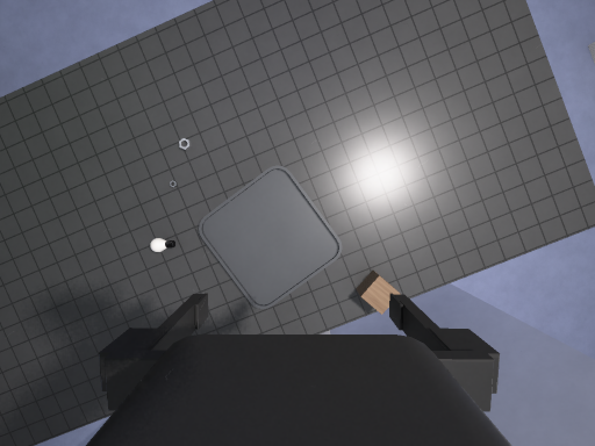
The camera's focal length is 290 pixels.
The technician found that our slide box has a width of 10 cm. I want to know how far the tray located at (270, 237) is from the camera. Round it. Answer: Around 47 cm.
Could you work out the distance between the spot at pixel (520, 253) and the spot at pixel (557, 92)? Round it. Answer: Around 26 cm.
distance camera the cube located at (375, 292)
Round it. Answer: Around 43 cm.
